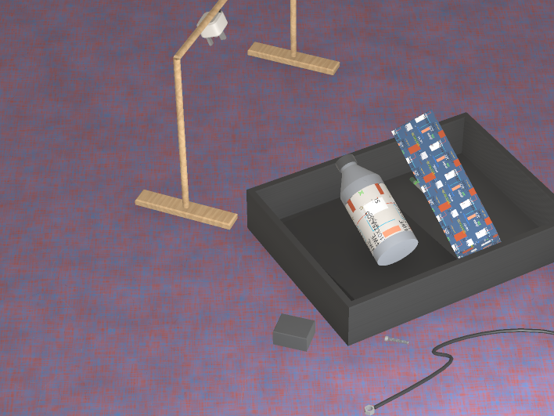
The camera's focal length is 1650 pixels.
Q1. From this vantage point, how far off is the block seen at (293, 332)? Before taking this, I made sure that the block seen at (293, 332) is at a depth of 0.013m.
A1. Roughly 2.34m. The 0.013m figure must have the wrong number or unit.

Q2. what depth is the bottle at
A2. Around 2.41m.

